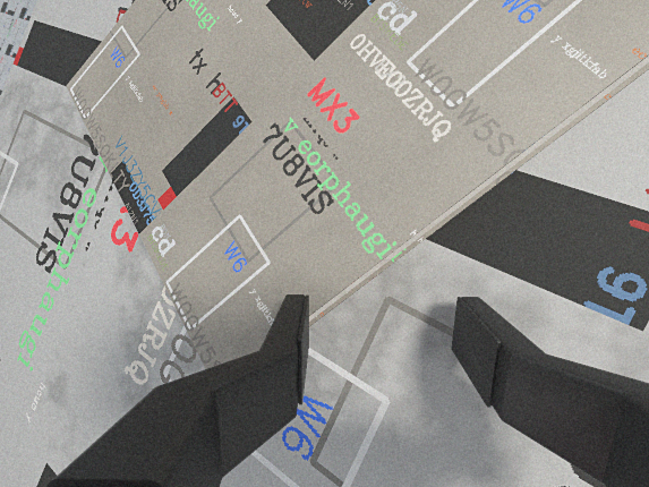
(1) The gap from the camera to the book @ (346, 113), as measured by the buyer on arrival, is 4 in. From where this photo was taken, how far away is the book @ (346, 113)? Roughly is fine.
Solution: According to the information above, 4 in.
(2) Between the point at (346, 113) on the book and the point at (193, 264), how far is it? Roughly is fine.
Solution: I get 3 in.
